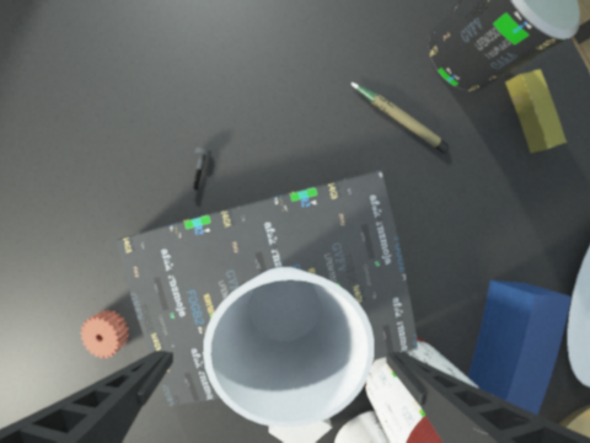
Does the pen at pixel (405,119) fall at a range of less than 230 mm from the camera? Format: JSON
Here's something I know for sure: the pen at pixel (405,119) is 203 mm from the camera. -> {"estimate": true}
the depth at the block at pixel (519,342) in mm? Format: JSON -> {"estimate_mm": 172}
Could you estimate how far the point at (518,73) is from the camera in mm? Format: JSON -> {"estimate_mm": 213}
